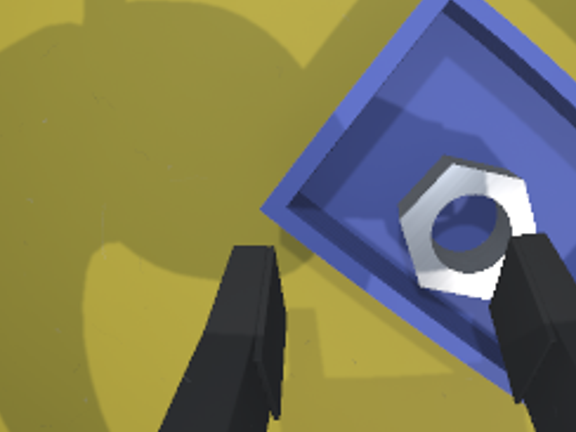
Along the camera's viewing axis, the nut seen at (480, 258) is 116 mm out.
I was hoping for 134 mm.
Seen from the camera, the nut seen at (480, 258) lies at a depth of 116 mm.
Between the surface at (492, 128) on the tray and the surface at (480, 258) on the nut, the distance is 35 mm.
